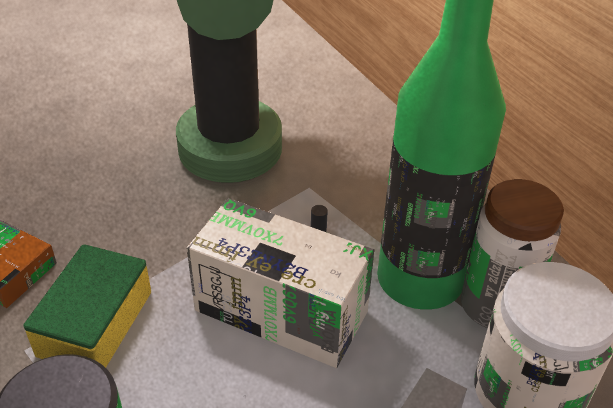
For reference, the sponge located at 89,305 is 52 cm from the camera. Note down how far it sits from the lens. 52 cm
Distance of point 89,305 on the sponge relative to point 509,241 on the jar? 28 cm
